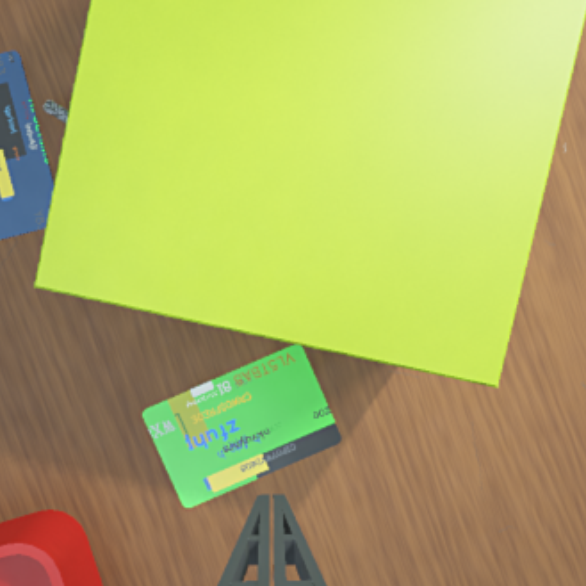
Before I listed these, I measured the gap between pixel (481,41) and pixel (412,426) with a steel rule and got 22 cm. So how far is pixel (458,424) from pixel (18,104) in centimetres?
33.8
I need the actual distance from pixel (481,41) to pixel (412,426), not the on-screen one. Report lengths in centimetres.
22
